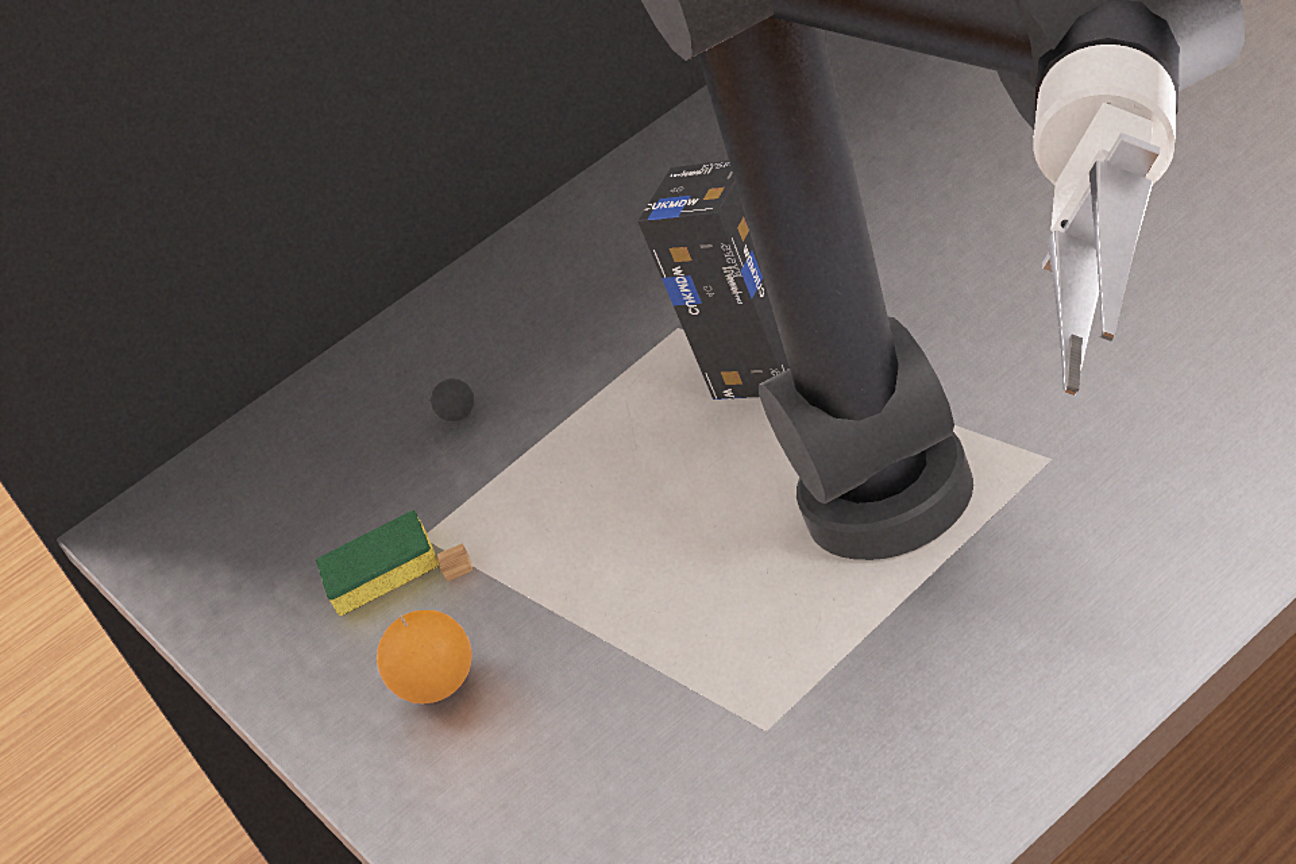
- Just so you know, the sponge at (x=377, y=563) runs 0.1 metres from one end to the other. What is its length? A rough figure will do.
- It's 0.1 metres.
